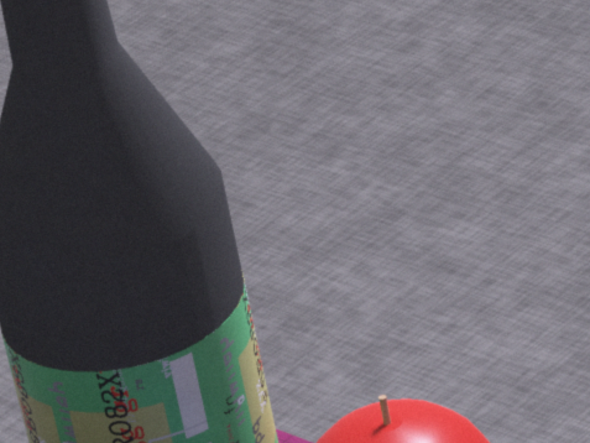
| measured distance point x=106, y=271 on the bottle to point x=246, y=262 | 203.1 cm |
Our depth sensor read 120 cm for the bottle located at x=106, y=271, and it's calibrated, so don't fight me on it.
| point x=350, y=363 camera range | 313.8 cm |
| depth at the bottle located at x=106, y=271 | 120 cm |
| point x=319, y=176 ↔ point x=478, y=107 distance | 16.1 cm |
